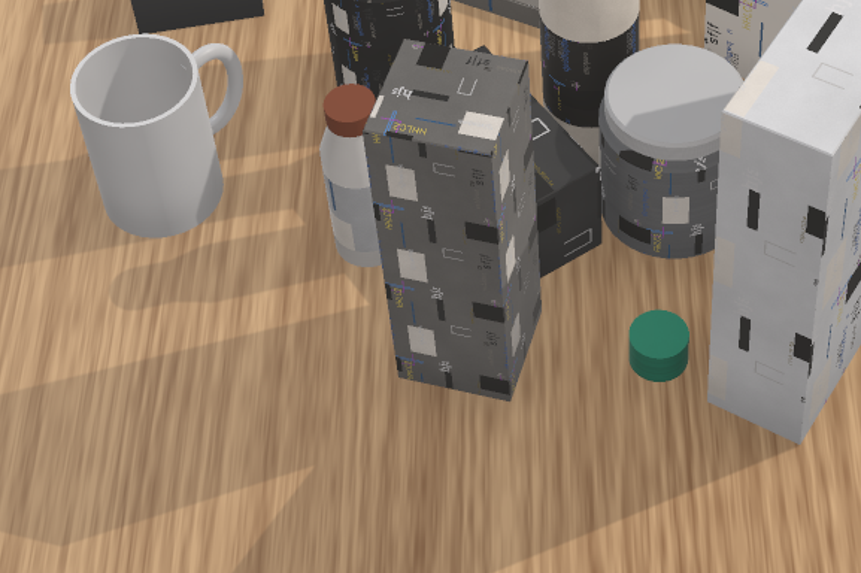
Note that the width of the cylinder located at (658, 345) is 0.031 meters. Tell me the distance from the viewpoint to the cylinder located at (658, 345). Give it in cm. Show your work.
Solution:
Physical size ≈ 3.1 cm, as given
Edge pixels: (628, 346), (688, 346)
Apparent size = 688 - 628 = 60 px
Focal length ≈ 2040 px
Distance = focal length * physical size / apparent size = 2040 * 3.1 / 60 = 105.4 cm
